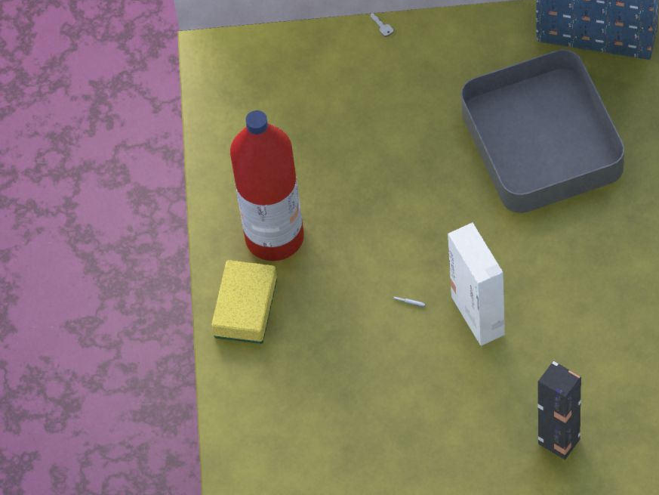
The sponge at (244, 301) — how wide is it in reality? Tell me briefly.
The sponge at (244, 301) has a width of 0.08 meters.
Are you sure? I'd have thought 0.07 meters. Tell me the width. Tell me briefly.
For the sponge at (244, 301), the width is 0.08 meters.
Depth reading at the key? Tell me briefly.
The depth of the key is 4.49 meters.
